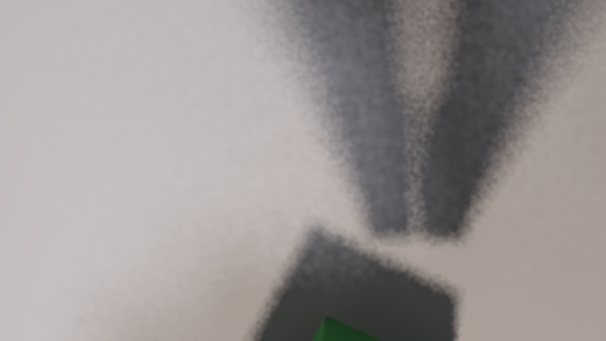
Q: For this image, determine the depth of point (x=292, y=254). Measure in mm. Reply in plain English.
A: Looks like 143 mm.
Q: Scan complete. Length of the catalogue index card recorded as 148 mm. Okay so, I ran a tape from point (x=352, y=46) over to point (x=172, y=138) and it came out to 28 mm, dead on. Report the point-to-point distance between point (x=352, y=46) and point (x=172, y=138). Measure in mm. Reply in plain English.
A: It's 28 mm.
